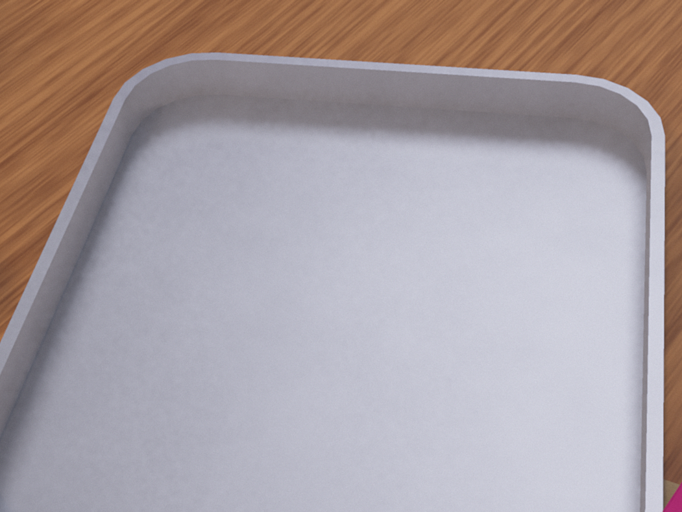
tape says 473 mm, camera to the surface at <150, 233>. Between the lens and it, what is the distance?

473 mm

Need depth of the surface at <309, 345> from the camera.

432 mm

